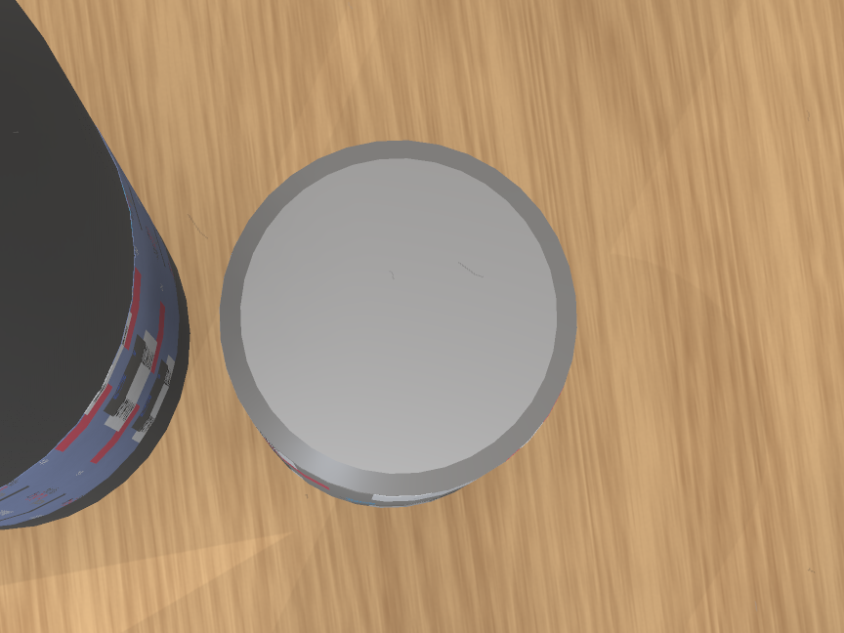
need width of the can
I'd estimate 0.065 m.

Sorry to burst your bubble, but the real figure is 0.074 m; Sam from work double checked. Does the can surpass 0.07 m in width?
yep

